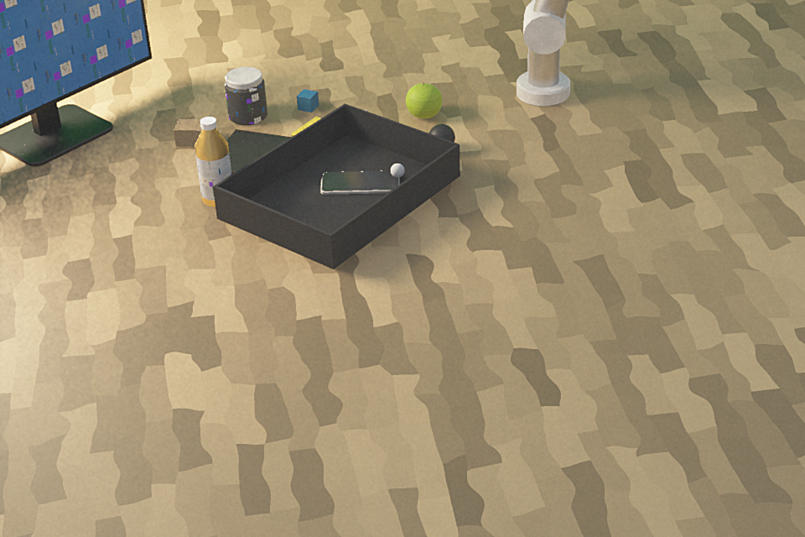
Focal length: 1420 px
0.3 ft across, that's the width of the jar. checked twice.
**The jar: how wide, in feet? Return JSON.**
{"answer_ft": 0.3}

